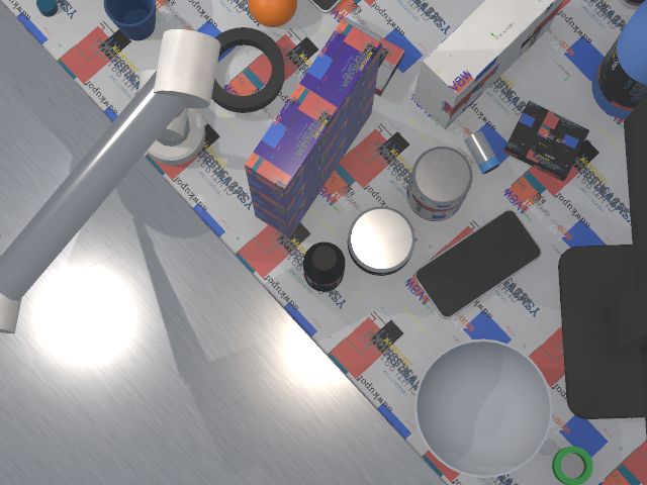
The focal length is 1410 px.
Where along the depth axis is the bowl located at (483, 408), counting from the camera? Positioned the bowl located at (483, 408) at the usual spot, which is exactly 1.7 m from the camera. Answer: The depth is 1.7 m.
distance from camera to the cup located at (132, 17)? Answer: Depth: 1.78 m.
